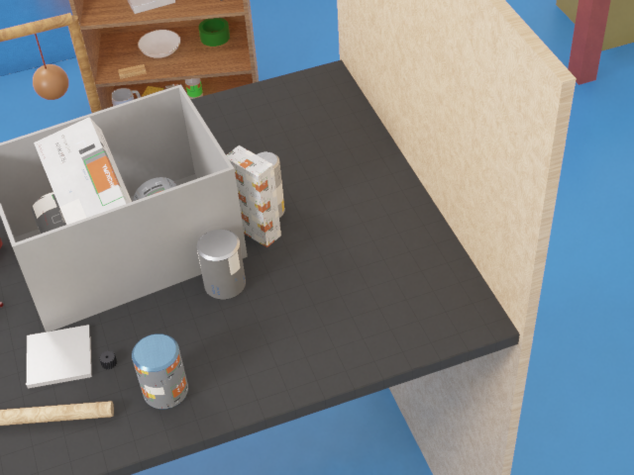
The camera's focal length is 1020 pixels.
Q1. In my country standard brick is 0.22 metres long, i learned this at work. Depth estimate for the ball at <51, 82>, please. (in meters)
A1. Depth: 1.89 metres.

